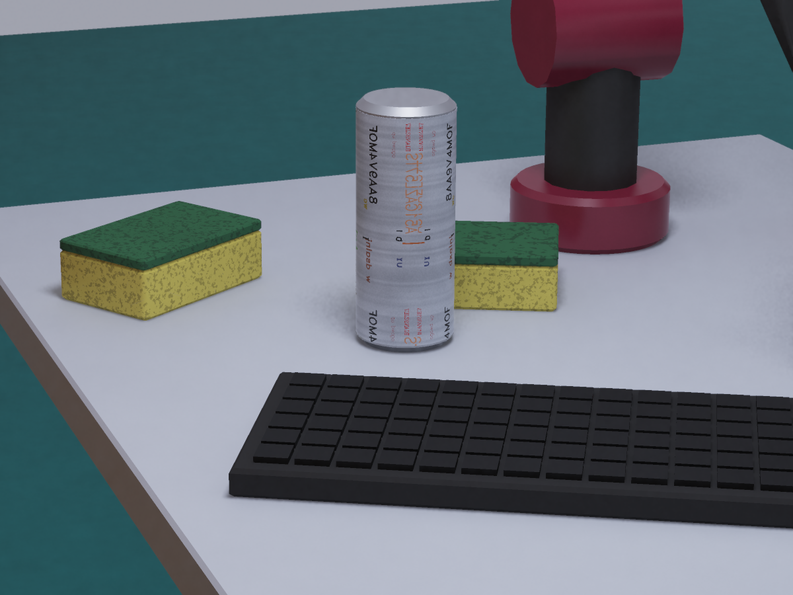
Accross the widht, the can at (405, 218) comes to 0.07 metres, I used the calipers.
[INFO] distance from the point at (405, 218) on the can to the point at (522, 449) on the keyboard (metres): 0.25
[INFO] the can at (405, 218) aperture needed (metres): 0.07
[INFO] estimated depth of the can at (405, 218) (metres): 1.6
